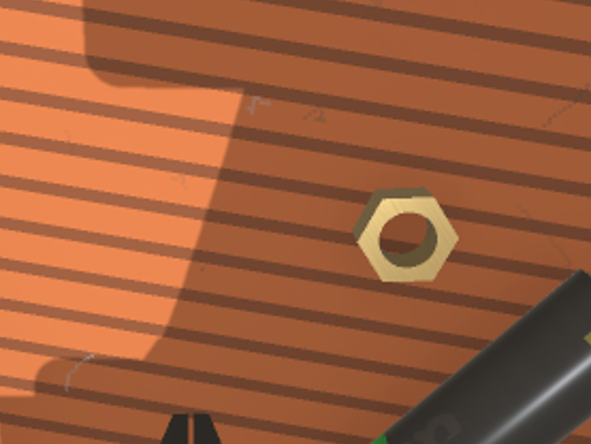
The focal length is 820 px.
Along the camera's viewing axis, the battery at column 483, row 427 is 15.4 cm out.
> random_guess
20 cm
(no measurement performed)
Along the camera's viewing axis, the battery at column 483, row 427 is 15.4 cm out.
